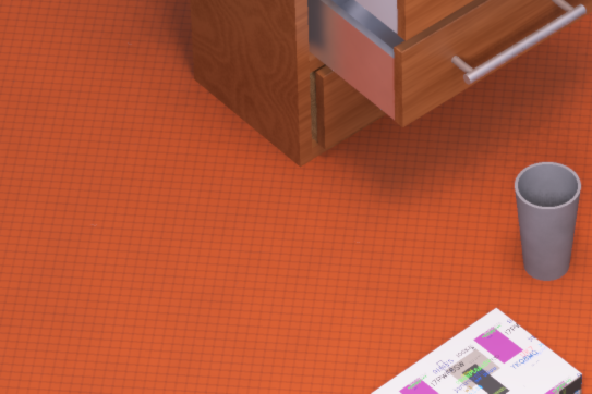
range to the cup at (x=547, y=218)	498 centimetres.
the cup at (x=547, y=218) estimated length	12 centimetres.
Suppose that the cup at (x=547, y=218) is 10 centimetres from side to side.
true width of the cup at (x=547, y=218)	10 centimetres.
